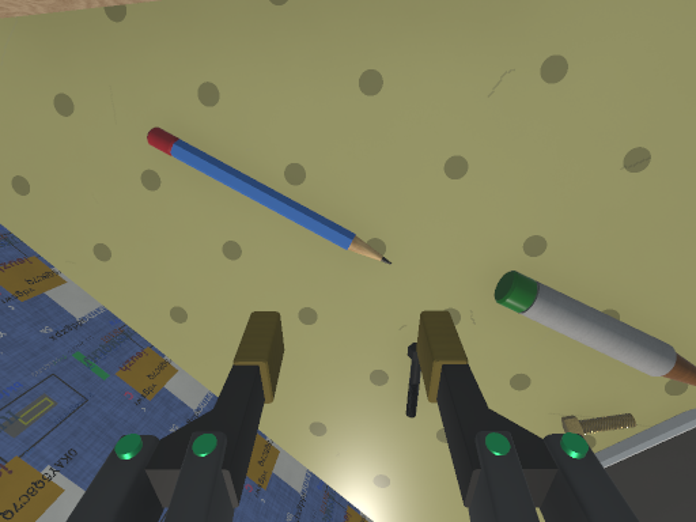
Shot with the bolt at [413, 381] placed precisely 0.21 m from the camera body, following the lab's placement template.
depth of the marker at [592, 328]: 0.177 m
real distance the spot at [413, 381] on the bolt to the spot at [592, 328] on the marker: 0.094 m
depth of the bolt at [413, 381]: 0.21 m
